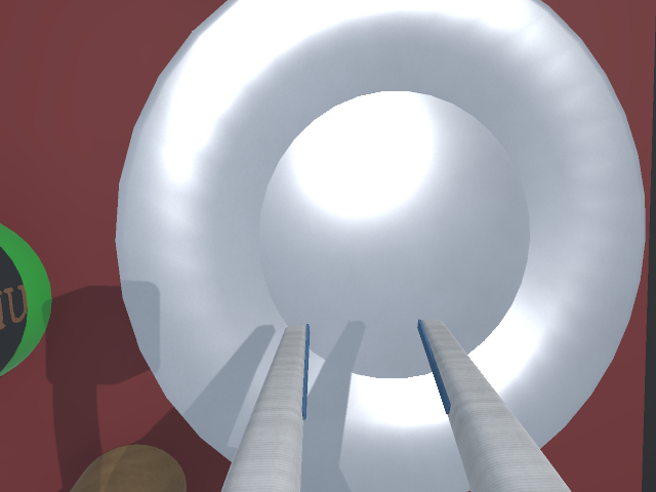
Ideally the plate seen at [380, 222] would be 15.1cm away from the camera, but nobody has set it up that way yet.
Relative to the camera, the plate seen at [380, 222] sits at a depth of 16cm.
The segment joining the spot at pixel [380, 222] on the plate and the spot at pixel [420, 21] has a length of 8.8cm.
